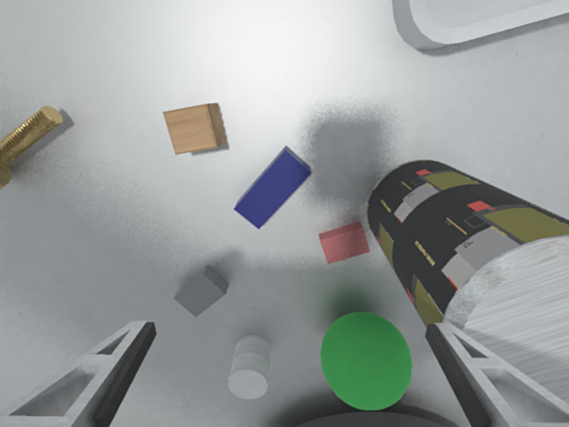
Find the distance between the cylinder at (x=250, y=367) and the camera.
It's 22.5 cm away.
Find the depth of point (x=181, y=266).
The camera is 23.3 cm from point (x=181, y=266).
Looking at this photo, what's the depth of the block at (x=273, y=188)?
Approximately 19 cm.
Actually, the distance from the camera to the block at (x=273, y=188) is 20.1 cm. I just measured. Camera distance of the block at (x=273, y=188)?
I'll go with the given 20.1 cm.
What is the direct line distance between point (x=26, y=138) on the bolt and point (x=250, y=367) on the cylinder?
Straight line: 22.1 cm.
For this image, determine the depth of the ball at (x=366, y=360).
The depth is 20.2 cm.
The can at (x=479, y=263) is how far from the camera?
10.1 cm.
